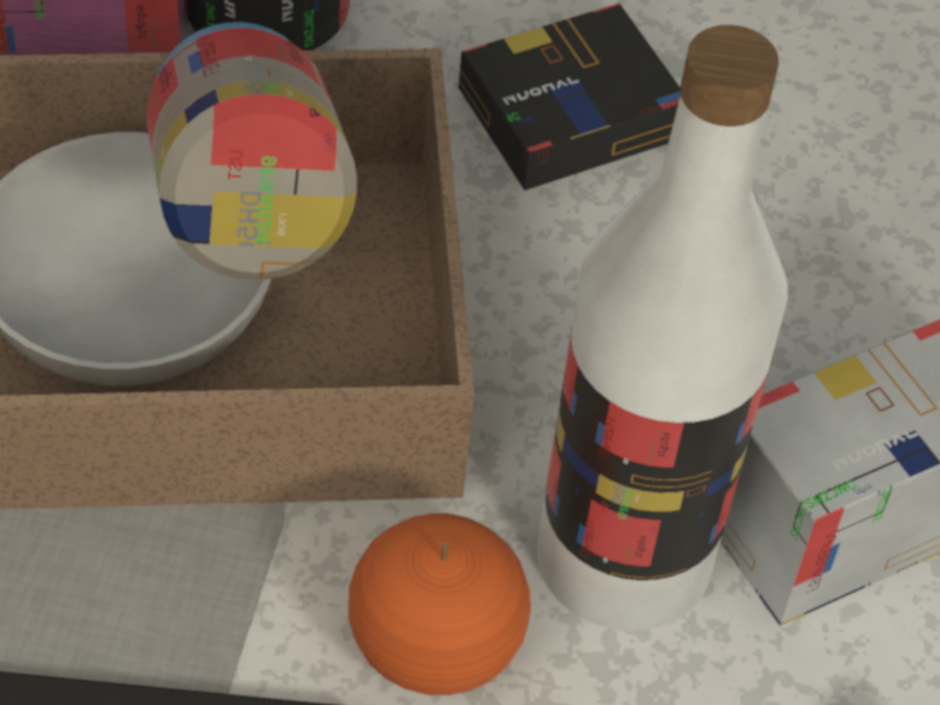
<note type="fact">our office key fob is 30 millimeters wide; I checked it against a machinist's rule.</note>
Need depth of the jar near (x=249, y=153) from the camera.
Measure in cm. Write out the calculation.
Actual size ~ 7.7 cm
Opposite edges: (157, 184), (337, 117)
Size in the image = sqrt((337 - 157)**2 + (184 - 117)**2) = 192 px
Focal length ~ 2320 px
Depth = focal length * actual size / size in the image = 2320 * 7.7 / 192 = 93.0 cm
